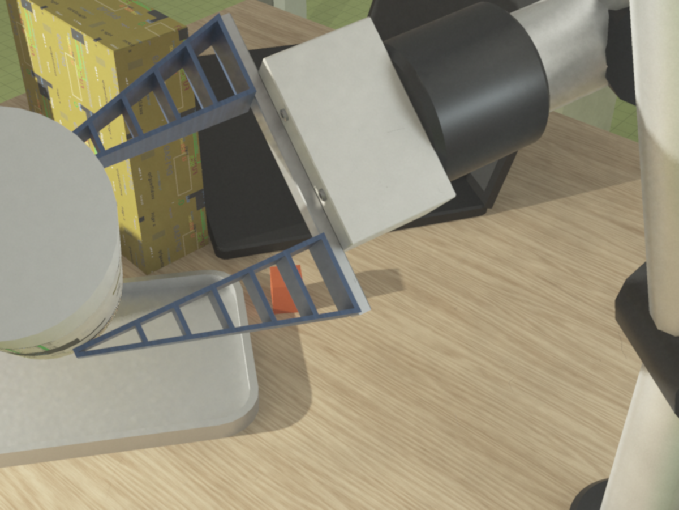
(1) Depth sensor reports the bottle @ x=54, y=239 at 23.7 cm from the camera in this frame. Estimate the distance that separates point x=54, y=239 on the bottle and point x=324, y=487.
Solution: 38.8 cm
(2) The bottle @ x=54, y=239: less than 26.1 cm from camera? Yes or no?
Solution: yes
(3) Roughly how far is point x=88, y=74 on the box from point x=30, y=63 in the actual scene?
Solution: 9.9 cm
